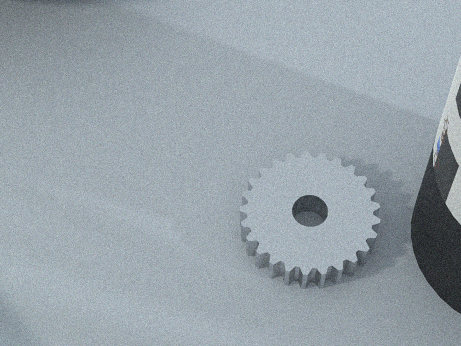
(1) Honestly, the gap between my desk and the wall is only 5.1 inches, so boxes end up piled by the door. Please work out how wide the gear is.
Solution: 1.6 inches
